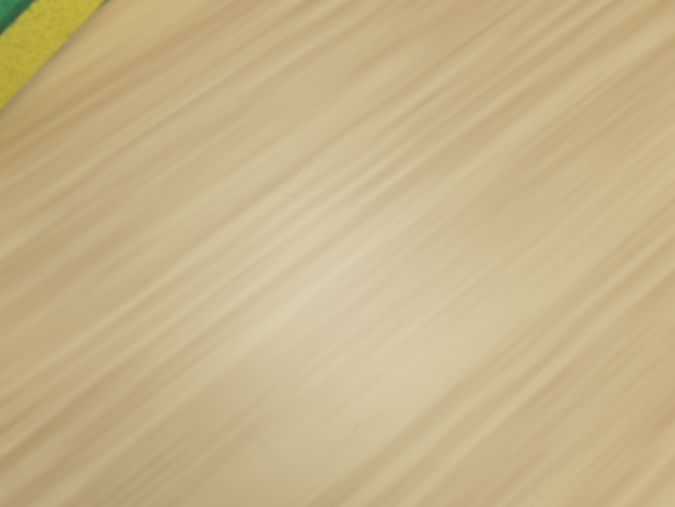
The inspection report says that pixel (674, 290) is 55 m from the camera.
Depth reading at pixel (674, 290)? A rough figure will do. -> About 0.2 m, going by the photo. Is 55 m a typo?
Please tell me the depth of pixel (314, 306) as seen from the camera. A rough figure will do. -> 0.2 m.
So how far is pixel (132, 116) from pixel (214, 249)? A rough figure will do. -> 0.04 m.
